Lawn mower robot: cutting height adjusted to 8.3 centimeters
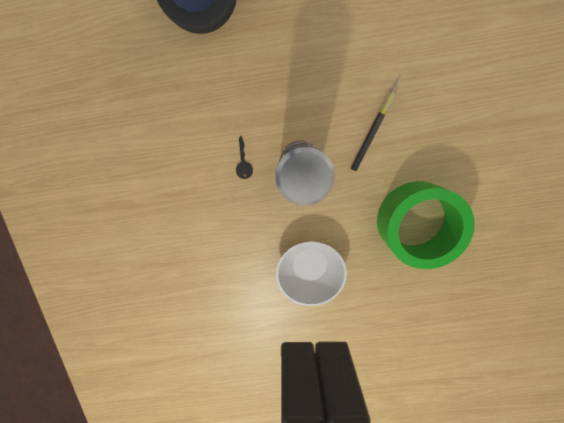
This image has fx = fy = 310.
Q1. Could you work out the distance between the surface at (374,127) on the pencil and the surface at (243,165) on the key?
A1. ~17 centimeters

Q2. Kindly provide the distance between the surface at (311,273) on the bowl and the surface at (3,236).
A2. ~162 centimeters

